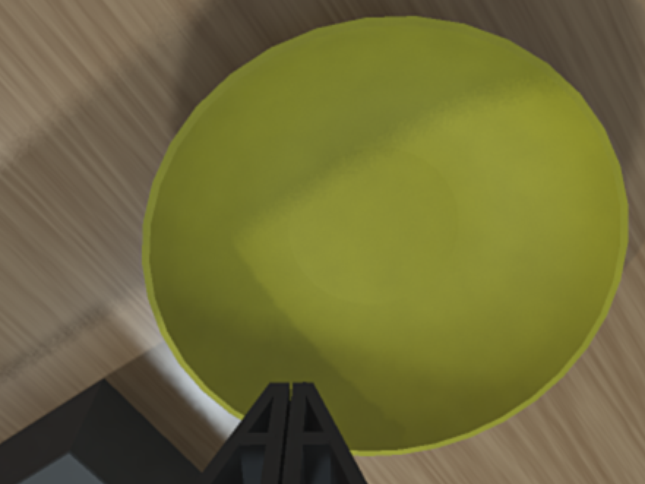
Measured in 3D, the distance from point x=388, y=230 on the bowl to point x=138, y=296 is 12.8 centimeters.
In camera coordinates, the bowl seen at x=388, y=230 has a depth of 28.8 centimeters.
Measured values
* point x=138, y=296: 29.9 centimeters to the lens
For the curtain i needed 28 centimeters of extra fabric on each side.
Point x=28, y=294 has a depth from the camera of 29.6 centimeters.
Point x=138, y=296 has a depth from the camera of 29.9 centimeters.
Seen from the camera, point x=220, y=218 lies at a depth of 26.8 centimeters.
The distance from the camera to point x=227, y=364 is 28 centimeters.
